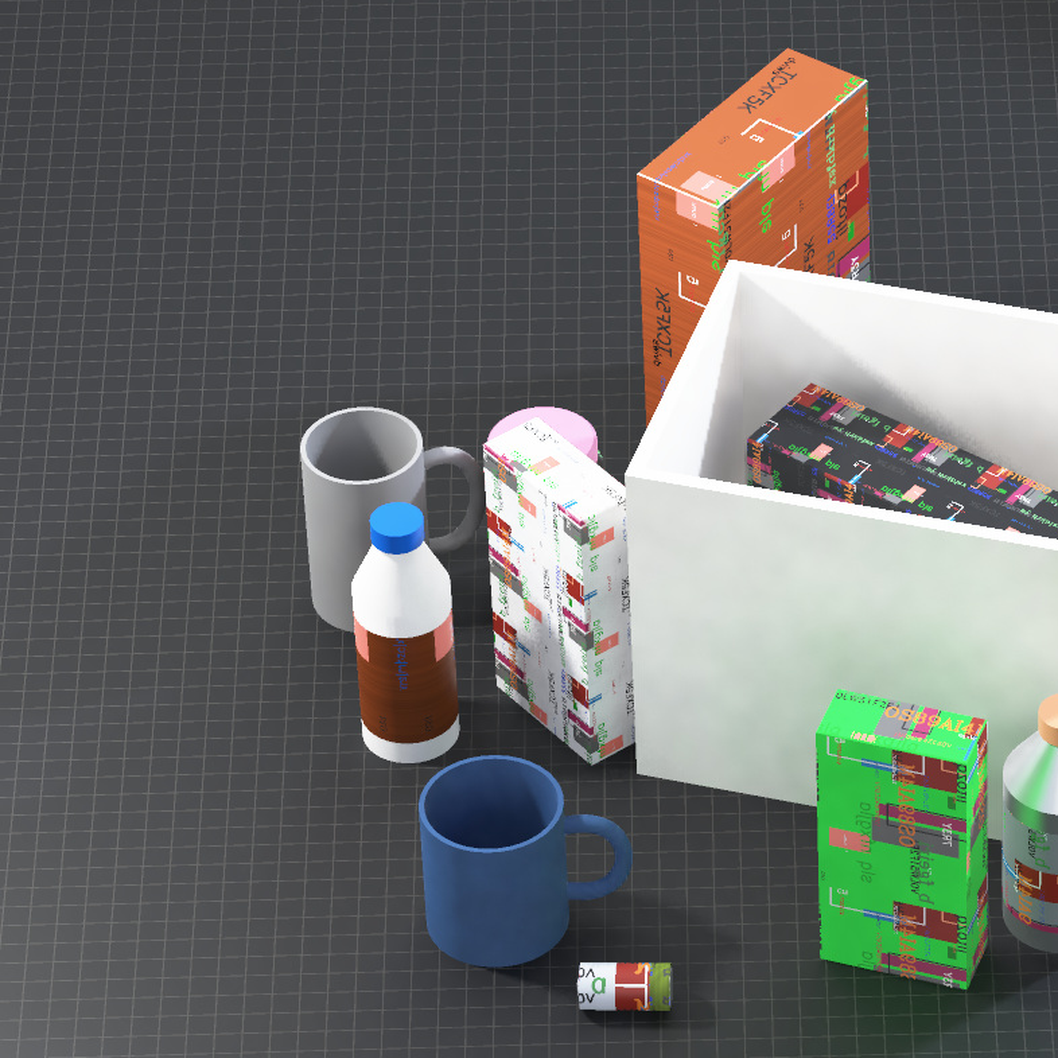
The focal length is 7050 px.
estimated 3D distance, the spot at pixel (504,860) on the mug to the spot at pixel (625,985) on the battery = 0.1m
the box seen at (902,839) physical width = 0.1m
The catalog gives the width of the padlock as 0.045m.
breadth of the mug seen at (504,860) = 0.1m
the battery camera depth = 3.8m
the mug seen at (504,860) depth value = 3.8m
